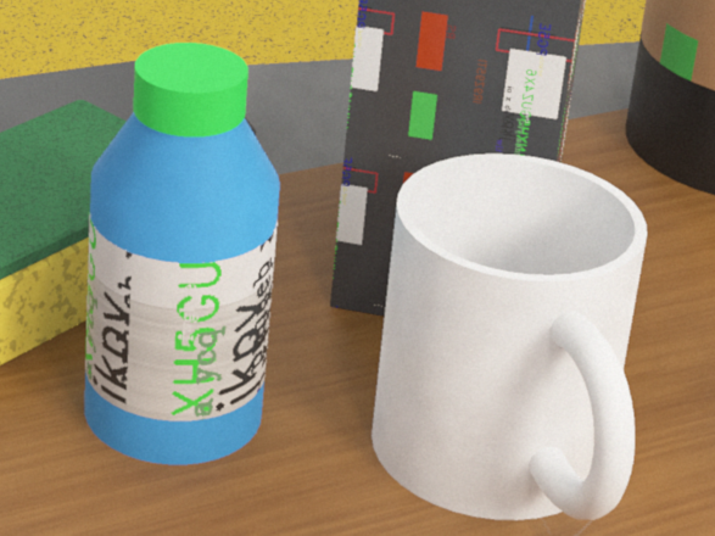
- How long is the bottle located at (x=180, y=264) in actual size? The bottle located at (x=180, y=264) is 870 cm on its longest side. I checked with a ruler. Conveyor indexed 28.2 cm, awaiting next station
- 870 cm can't be right. It looks like about 11.8 cm.
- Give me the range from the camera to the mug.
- 52.2 cm
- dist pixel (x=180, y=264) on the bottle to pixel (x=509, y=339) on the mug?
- 8.8 cm
